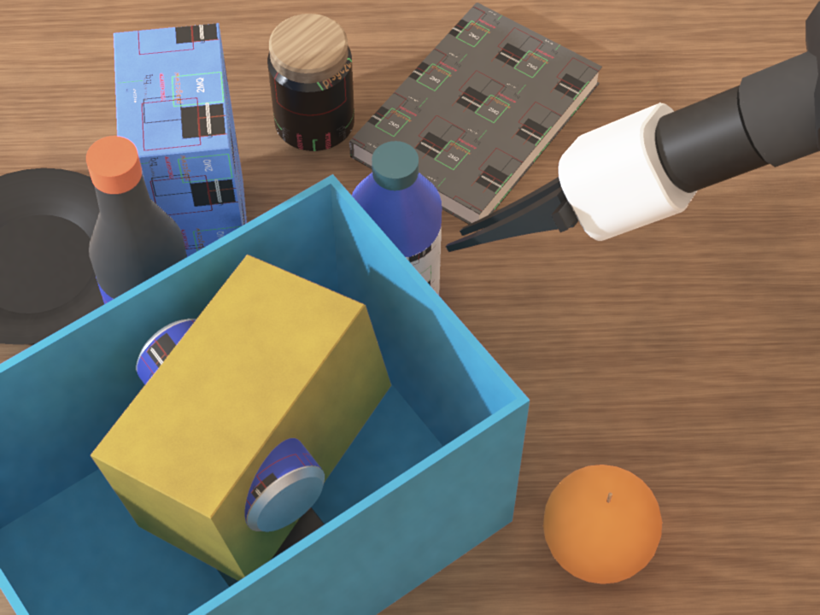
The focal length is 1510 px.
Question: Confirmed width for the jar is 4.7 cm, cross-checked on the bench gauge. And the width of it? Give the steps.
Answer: Actual size ≈ 4.7 cm (your figure)
Answer: 4.7 cm
